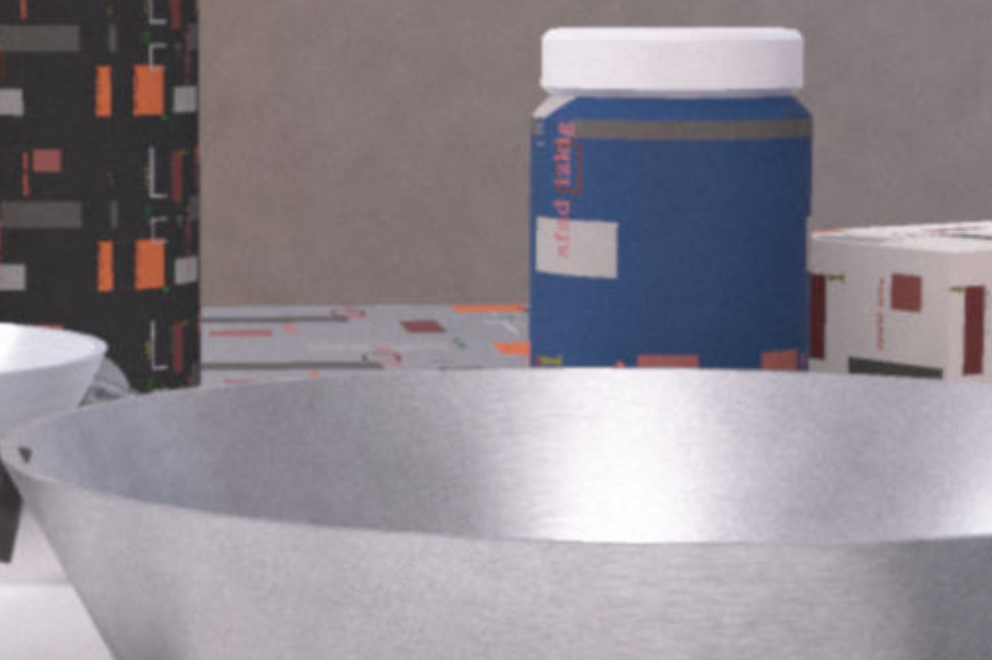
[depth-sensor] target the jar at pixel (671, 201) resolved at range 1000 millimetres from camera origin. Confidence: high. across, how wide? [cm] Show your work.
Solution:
Distance = 100.0 cm (your figure)
Endpoints: (532, 196), (812, 200)
Size in the image = sqrt((812 - 532)^2 + (200 - 196)^2) = 280 px
Focal length ≈ 3310 px
Actual size = distance * size in the image / focal length = 100.0 * 280 / 3310 = 8.5 cm
